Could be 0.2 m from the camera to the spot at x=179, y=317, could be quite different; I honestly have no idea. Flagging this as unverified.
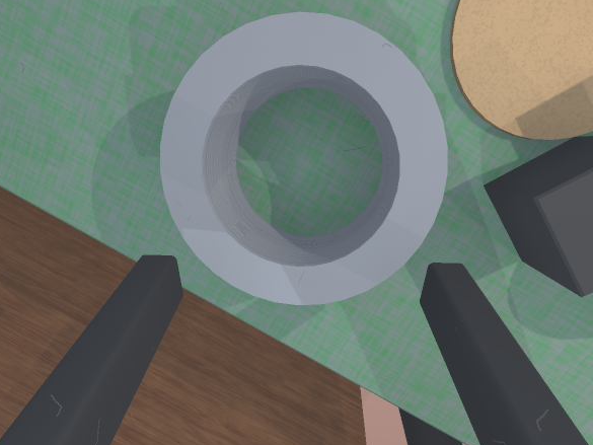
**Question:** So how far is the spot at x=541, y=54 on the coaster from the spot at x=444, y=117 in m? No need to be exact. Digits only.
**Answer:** 0.05

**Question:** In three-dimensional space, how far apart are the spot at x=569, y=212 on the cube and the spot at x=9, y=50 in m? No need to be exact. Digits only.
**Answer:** 0.27

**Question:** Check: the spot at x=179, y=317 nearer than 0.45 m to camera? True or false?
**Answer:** false

